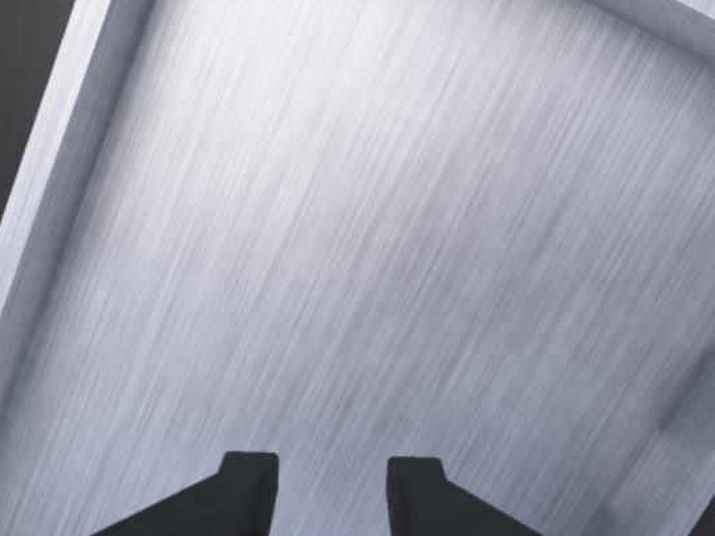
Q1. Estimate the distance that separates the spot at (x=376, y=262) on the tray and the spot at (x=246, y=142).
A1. 42 mm

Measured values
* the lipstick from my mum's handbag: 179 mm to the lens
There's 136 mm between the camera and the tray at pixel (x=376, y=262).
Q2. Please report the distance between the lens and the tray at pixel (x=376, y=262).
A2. 136 mm

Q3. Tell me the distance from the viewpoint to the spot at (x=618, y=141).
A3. 131 mm

